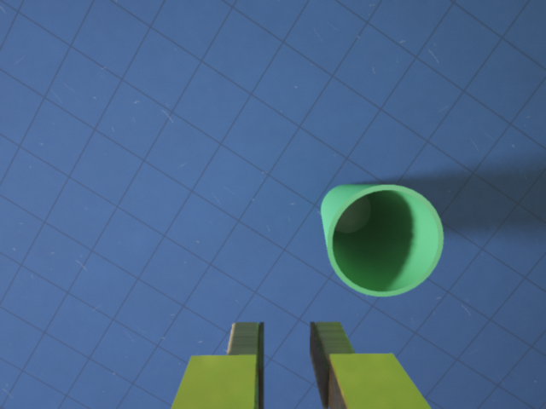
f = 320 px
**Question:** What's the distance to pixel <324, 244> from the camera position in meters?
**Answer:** 0.304 m.

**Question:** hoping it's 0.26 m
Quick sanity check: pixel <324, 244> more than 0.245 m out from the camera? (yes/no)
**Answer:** Yes.

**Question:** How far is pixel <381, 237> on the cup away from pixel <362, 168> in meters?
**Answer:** 0.068 m.

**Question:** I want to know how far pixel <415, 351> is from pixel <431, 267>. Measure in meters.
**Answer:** 0.173 m.

